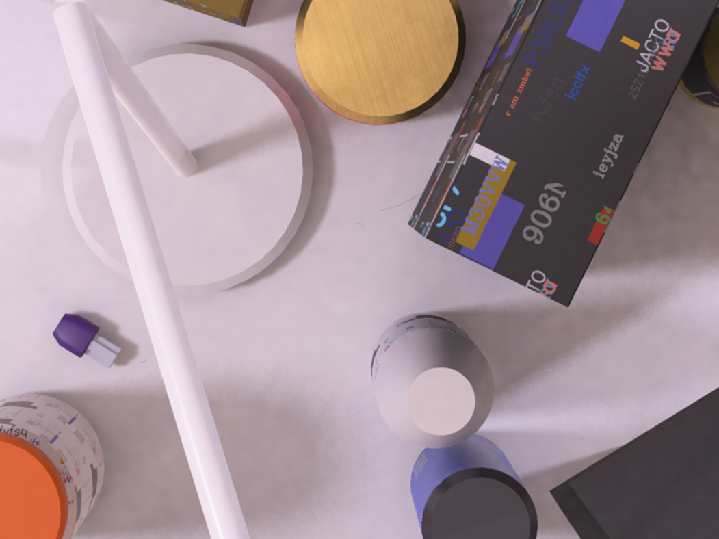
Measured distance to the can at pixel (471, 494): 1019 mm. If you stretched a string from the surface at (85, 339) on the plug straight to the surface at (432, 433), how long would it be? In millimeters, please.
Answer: 236 mm
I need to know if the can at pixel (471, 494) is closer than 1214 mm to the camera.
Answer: Yes
